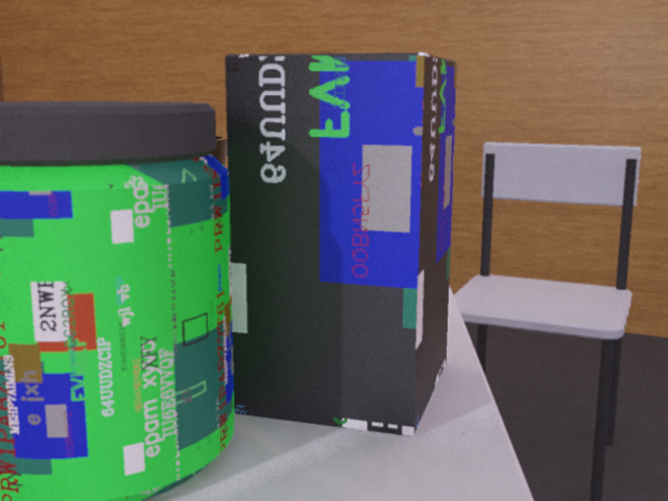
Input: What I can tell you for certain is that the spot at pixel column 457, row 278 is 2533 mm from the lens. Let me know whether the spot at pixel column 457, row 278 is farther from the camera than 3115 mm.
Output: Nope
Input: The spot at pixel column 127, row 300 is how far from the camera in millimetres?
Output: 143
